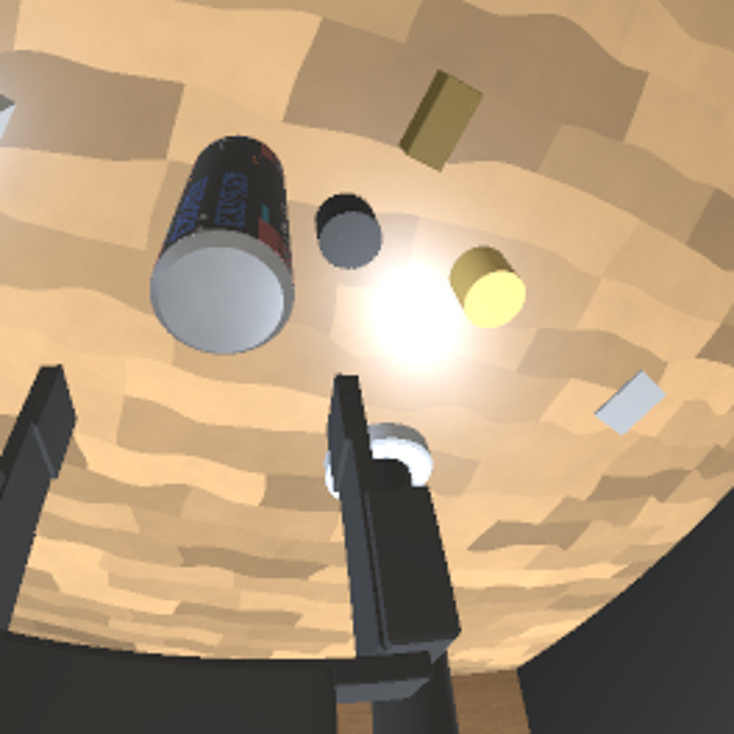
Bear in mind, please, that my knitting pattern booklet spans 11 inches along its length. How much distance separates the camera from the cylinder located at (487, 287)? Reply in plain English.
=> Its depth is about 12.6 inches.
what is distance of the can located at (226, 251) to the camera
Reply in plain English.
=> Around 6.7 inches.
